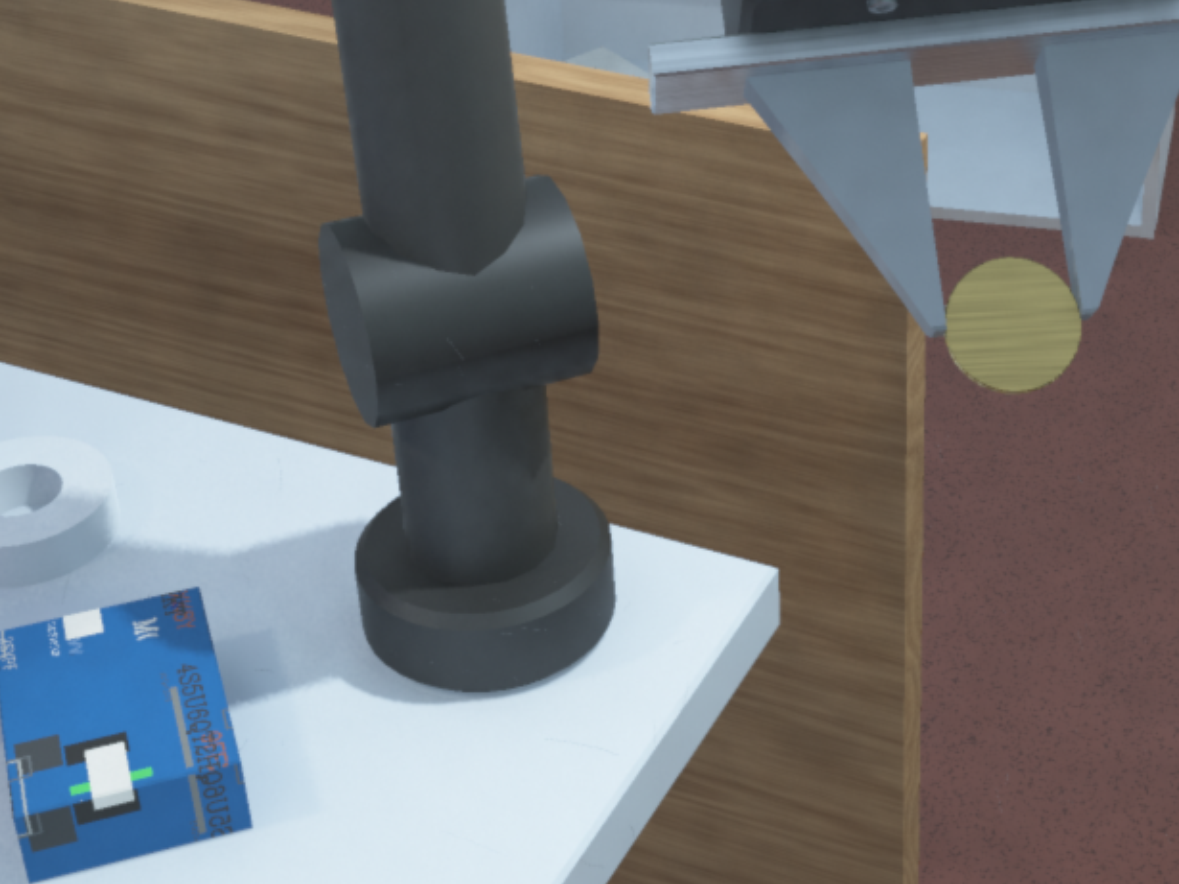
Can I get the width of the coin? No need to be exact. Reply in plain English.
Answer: The physical width of the coin comes out to 2 centimeters.
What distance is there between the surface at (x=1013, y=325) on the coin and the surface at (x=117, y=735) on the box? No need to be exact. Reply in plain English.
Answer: The 3D distance between the surface at (x=1013, y=325) on the coin and the surface at (x=117, y=735) on the box comes to 49 centimeters.
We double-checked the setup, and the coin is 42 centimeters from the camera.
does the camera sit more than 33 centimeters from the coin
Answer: Yes.
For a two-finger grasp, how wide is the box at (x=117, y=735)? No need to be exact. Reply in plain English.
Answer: In reality, the box at (x=117, y=735) is 7 centimeters wide.
